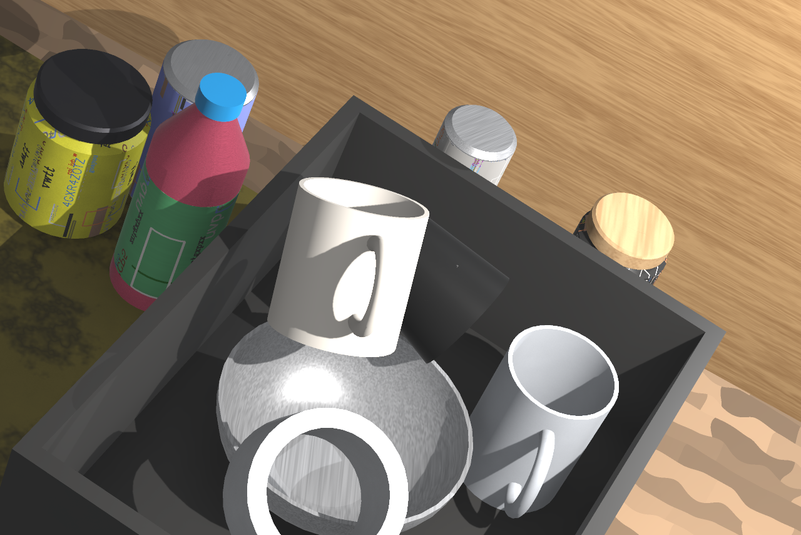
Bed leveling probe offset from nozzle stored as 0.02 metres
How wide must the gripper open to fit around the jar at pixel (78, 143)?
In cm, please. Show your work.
Distance ≈ 136.1 cm
Edge pixels: (19, 124), (138, 163)
Size in pixels = √((138 - 19)² + (163 - 124)²) = 125 px
Focal length ≈ 2050 px
Physical size = distance · size in pixels / focal length = 136.1 · 125 / 2050 = 8.3 cm
